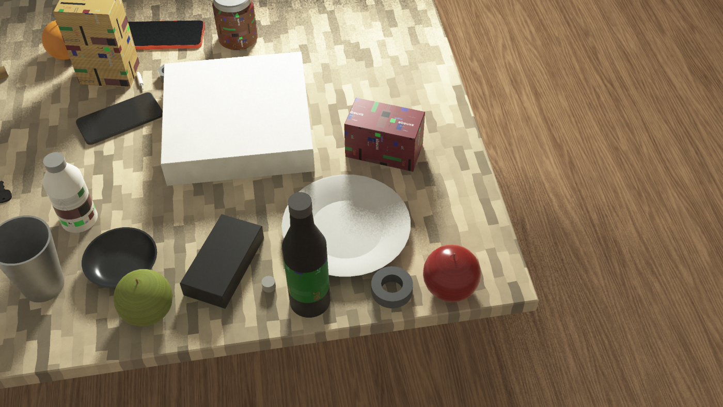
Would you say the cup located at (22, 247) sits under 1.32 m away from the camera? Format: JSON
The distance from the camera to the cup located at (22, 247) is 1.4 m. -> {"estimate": false}
